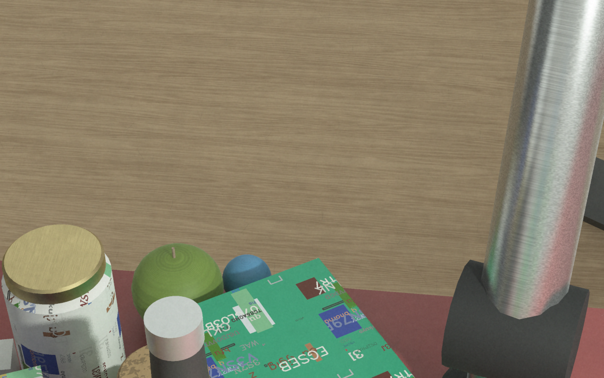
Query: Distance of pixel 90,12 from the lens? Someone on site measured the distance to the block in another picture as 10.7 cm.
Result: The depth is 296.8 cm.
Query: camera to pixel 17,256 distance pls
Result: Roughly 90.8 cm from the viewpoint.
